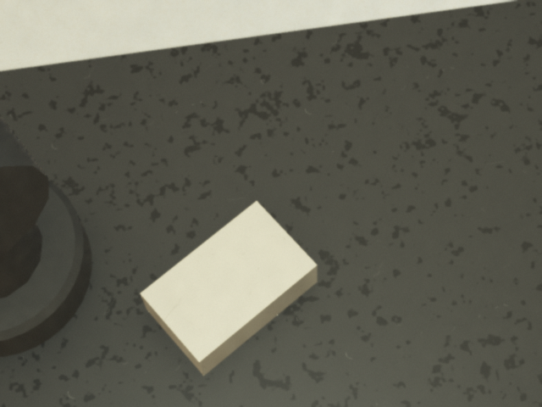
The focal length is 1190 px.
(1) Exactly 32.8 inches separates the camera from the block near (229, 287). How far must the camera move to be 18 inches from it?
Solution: That would be 14.8 inches.
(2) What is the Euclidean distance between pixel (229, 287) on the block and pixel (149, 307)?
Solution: The straight-line distance between pixel (229, 287) on the block and pixel (149, 307) is 2.4 inches.
